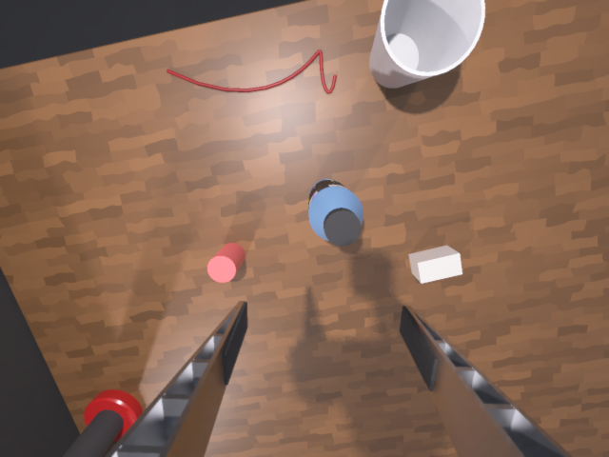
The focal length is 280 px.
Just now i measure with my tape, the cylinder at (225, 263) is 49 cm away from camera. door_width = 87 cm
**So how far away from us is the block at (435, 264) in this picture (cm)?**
roughly 51.7 cm

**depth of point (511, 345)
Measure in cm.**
roughly 61.2 cm

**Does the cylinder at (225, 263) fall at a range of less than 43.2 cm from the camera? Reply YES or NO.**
NO

